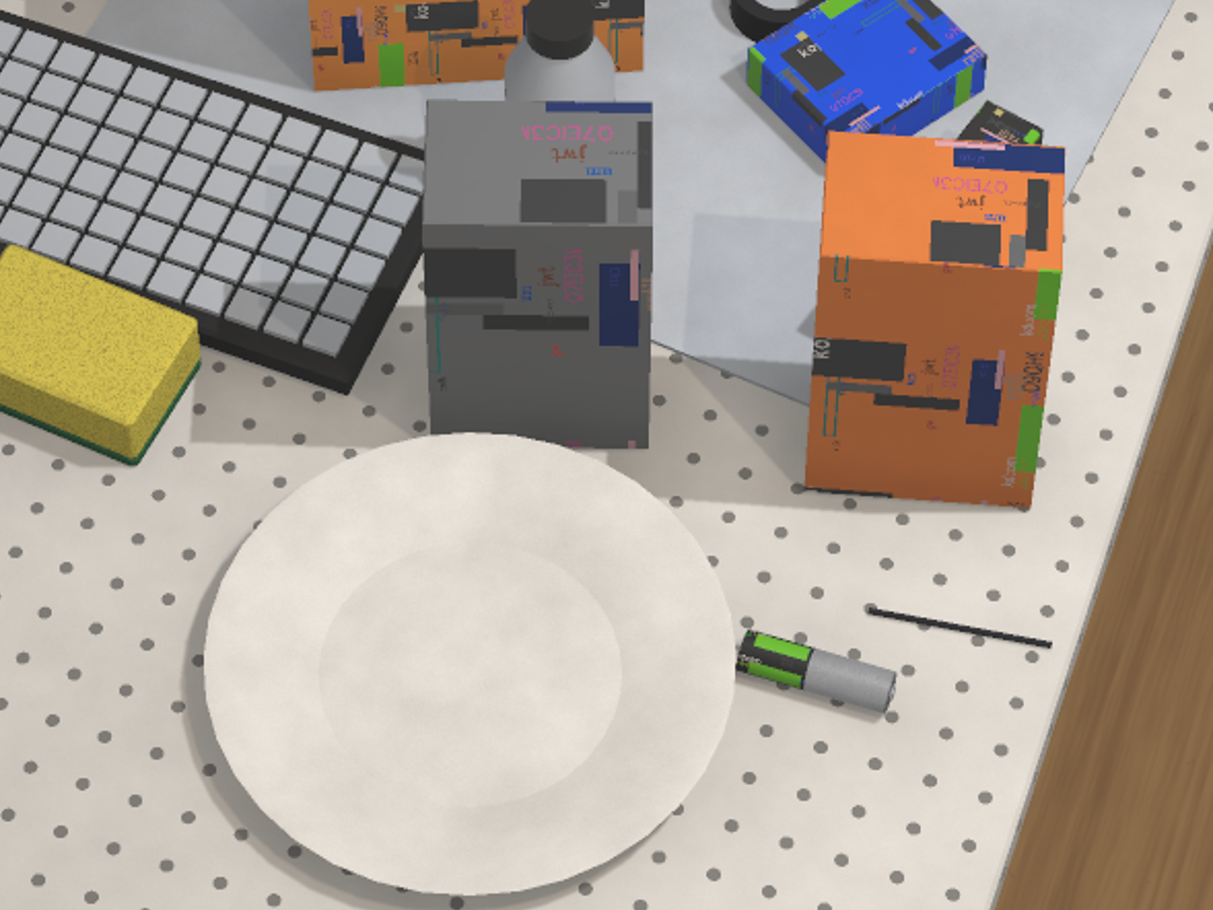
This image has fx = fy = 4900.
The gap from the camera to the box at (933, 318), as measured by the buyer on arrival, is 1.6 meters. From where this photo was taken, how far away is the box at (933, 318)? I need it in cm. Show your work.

Distance from the camera ≈ 160.0 cm (as stated)
Answer: 160.0 cm
